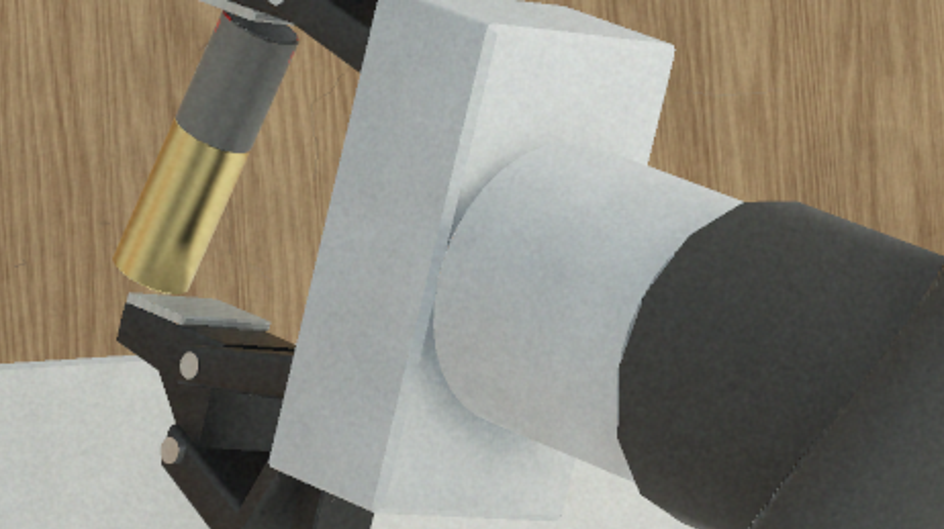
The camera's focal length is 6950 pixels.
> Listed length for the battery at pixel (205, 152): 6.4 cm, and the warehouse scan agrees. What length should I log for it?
6.4 cm.
